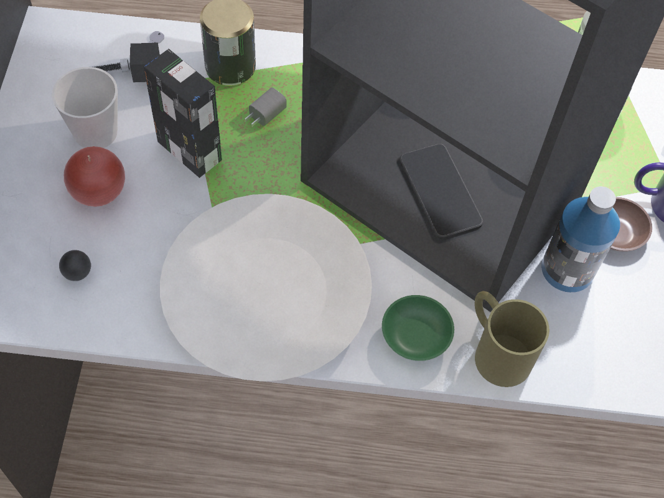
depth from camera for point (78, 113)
The depth is 1423mm.
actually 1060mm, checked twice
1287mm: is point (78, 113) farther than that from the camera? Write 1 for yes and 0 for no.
0
